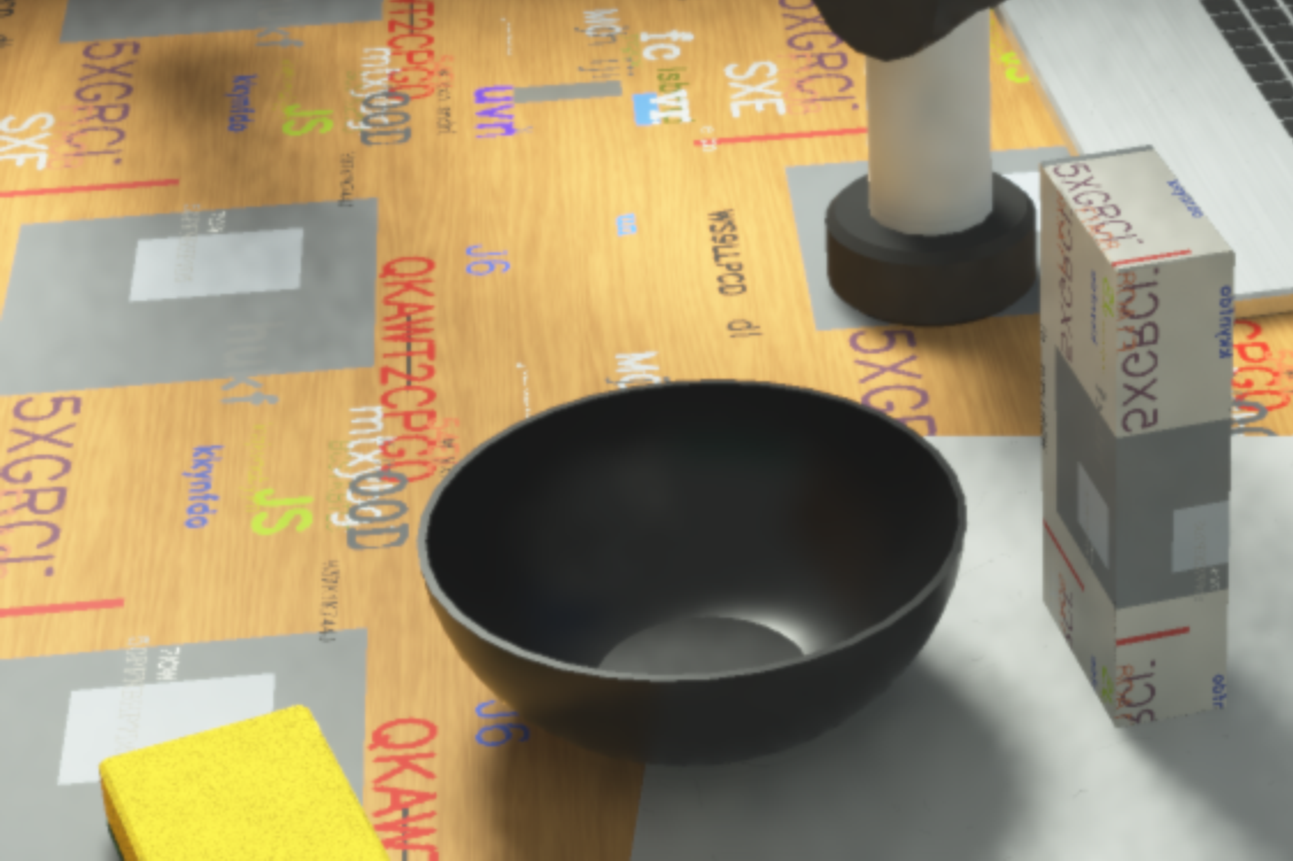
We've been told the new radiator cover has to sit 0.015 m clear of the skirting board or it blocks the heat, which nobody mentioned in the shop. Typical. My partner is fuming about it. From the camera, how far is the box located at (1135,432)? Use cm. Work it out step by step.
Actual span ≈ 19.5 cm
Edges: (1137, 148), (1137, 722)
Span in pixels = 722 − 148 = 574 px
Focal length ≈ 3620 px
Distance from the camera = focal length × actual span / span in pixels = 3620 × 19.5 / 574 = 123.0 cm
